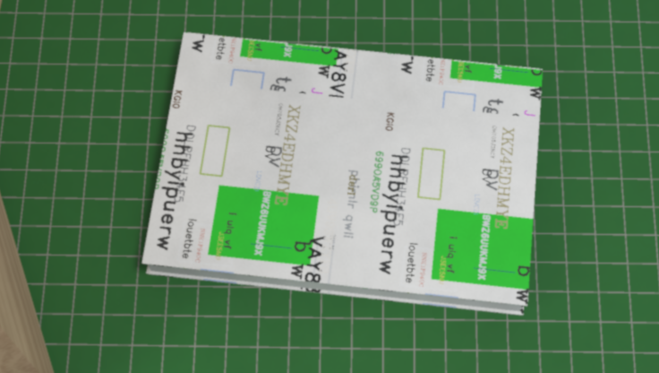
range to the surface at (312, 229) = 66.7 centimetres.
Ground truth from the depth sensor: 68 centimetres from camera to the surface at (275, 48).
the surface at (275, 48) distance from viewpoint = 68 centimetres.
